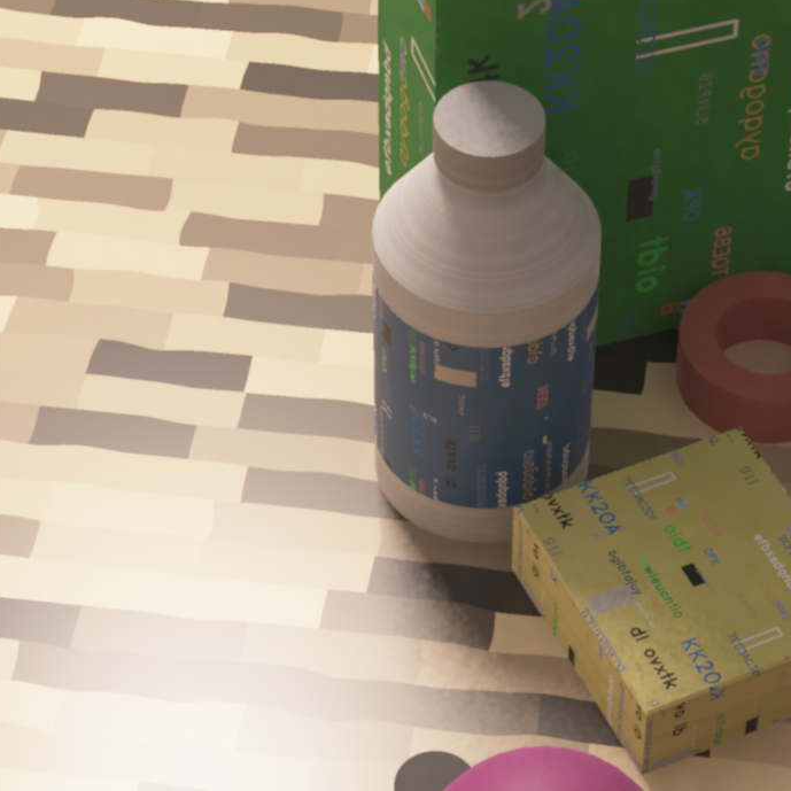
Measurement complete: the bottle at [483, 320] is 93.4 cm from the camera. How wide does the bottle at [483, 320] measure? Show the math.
Depth ≈ 93.4 cm (as stated)
Endpoints: (373, 311), (596, 311)
Apparent size = 596 - 373 = 223 px
Focal length ≈ 3370 px
Real size = depth · apparent size / focal length = 93.4 · 223 / 3370 = 6.2 cm
